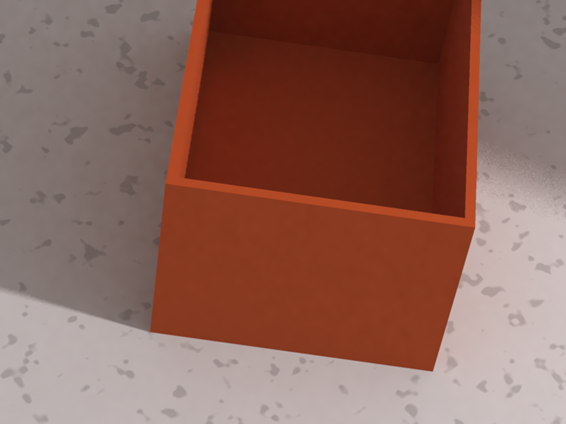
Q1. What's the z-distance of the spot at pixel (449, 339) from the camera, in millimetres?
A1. I'd say 706 millimetres.

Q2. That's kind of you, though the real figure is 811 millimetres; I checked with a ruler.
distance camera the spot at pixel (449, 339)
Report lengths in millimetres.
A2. I'll go with the given 811 millimetres.

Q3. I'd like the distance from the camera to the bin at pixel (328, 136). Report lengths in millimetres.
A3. That's 876 millimetres.

